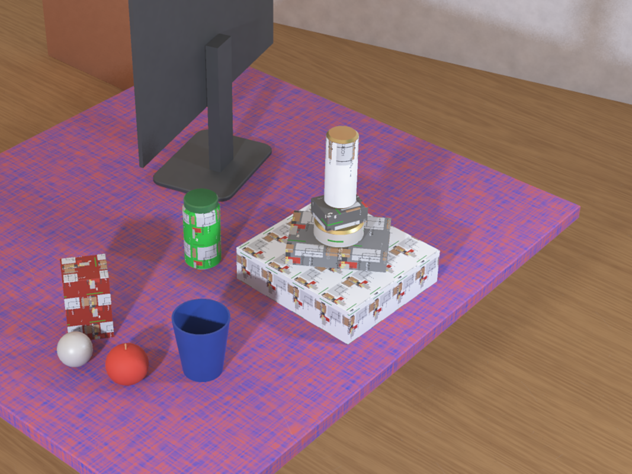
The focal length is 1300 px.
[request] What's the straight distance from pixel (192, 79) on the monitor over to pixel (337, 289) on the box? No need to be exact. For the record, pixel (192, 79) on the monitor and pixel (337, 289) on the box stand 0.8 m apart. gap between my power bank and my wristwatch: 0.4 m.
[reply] 0.8 m
